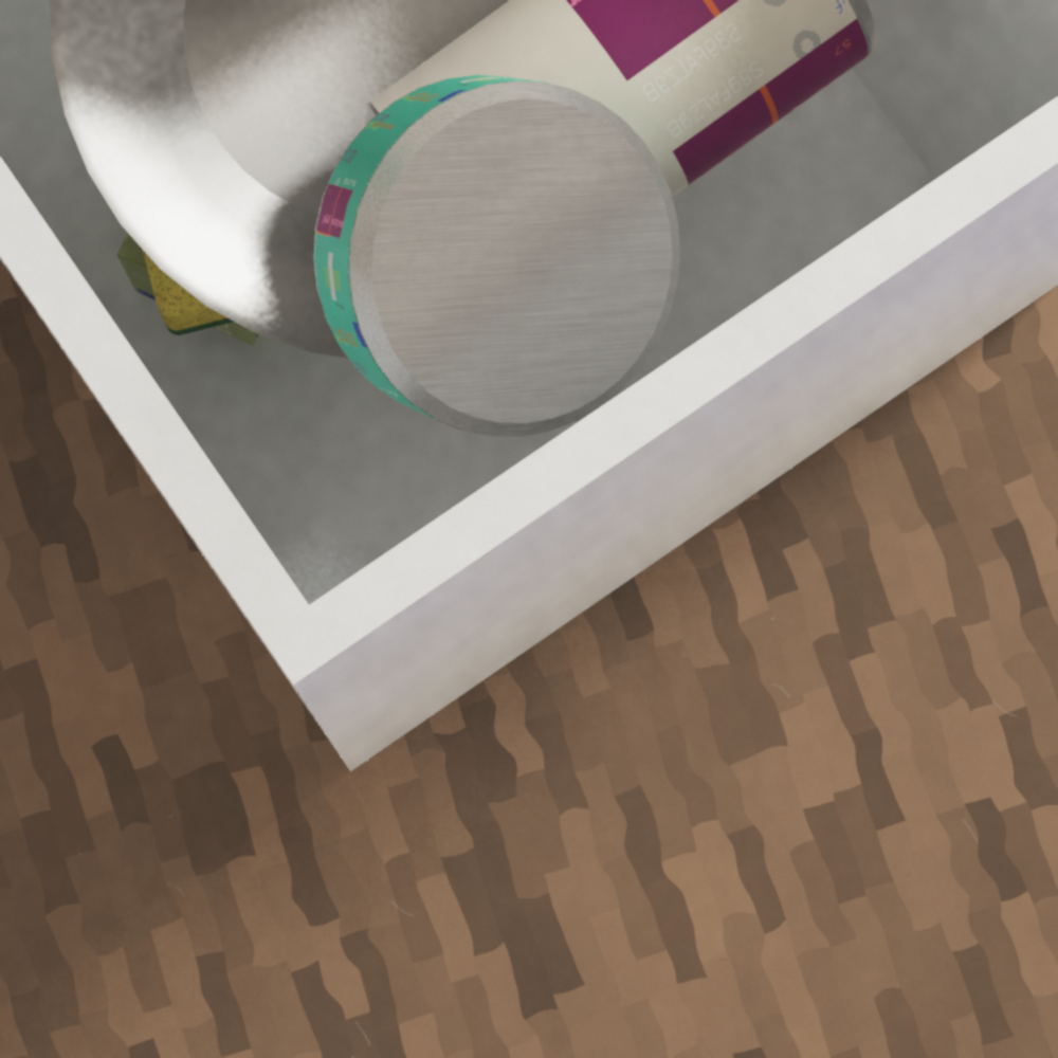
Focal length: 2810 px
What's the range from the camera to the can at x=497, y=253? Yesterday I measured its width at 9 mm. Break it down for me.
9 mm can't be right, so I'll go by the picture.
Real size ≈ 8.8 cm
Edges: (328, 184), (666, 319)
Size in pixels = √((666 - 328)² + (319 - 184)²) = 364 px
Depth = focal length · real size / size in pixels = 2810 · 8.8 / 364 = 67.9 cm
